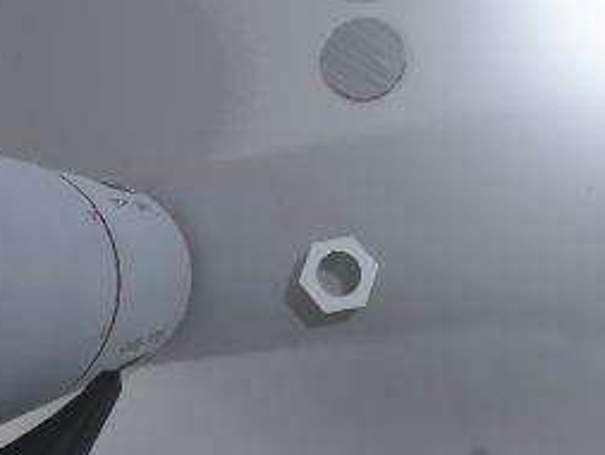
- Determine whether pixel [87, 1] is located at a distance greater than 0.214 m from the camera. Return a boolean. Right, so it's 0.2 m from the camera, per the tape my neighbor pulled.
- False
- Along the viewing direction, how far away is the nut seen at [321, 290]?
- 0.182 m
